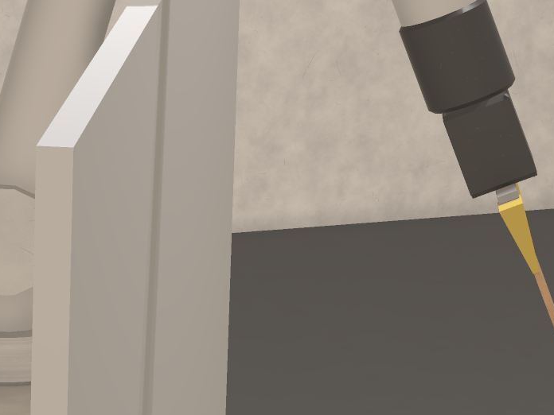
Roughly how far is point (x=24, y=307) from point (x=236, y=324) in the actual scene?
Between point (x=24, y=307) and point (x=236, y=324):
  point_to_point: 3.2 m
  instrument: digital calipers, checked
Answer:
3.2 m
